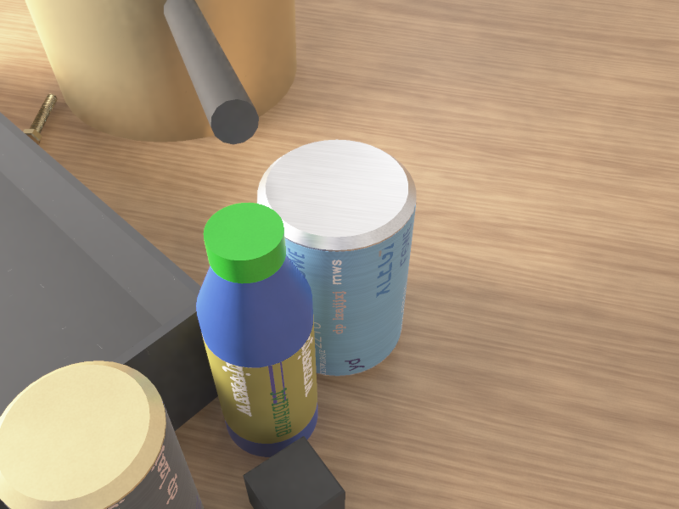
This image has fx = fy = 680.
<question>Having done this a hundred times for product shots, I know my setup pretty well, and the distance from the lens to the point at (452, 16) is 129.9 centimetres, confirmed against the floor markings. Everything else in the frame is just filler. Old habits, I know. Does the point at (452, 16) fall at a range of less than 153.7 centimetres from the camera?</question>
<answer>yes</answer>
